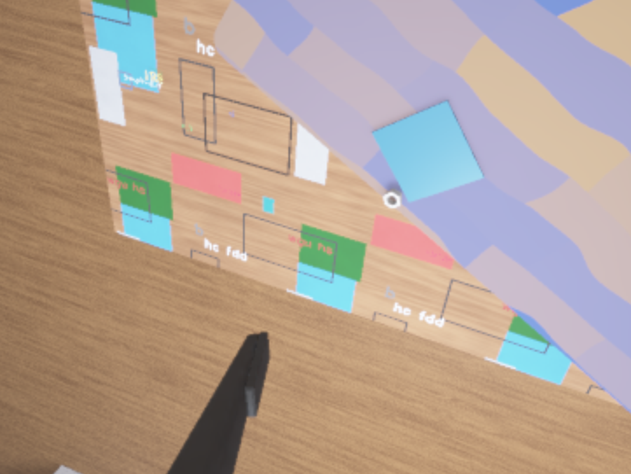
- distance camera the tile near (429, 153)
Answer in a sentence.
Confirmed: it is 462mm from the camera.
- The z-distance from the camera to the tile near (429, 153) is 462mm.
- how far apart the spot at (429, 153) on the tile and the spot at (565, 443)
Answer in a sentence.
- The Euclidean distance from the spot at (429, 153) on the tile to the spot at (565, 443) measures 1541mm.
